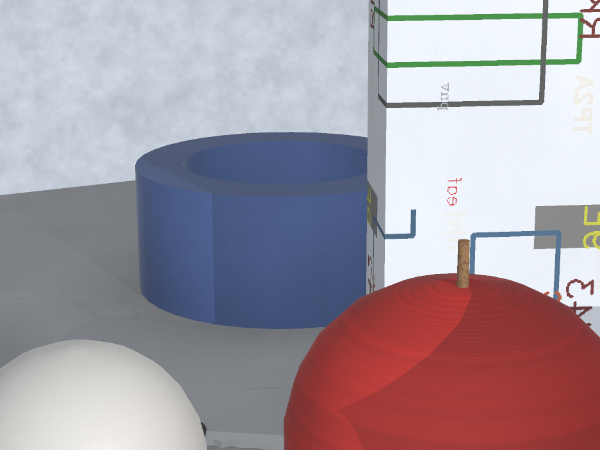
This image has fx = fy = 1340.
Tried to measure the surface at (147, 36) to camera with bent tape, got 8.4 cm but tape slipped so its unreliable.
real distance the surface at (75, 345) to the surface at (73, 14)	267.4 cm
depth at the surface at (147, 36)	293.6 cm
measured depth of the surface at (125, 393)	28.3 cm
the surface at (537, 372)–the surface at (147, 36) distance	273.3 cm
